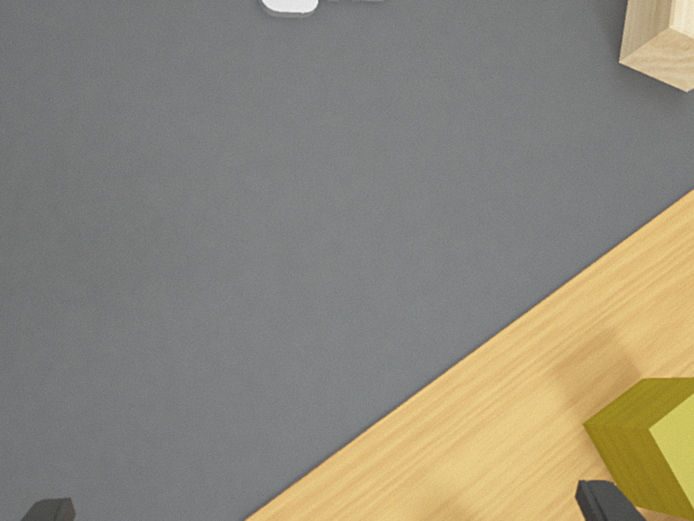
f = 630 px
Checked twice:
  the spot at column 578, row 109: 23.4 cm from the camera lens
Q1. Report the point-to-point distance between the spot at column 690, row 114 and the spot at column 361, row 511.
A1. 19.7 cm

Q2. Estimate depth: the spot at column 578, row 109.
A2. 23.4 cm

